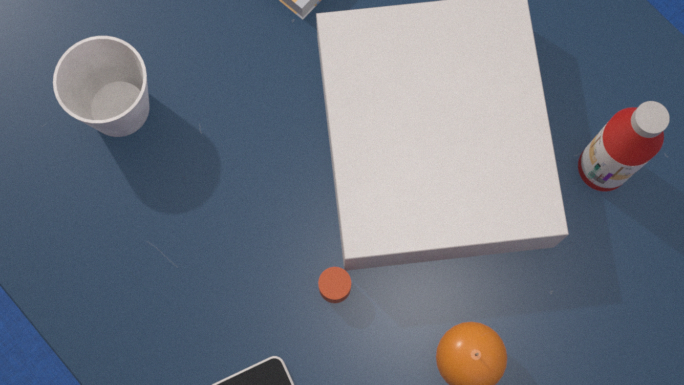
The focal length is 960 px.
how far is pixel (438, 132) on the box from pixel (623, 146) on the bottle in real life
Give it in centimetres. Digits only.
18
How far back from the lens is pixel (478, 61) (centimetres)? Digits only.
96
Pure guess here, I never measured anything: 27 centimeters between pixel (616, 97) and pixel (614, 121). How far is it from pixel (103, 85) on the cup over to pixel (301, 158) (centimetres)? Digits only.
22
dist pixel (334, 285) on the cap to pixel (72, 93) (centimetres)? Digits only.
33
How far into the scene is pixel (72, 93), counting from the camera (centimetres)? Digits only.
96
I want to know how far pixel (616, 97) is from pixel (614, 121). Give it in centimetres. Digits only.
14
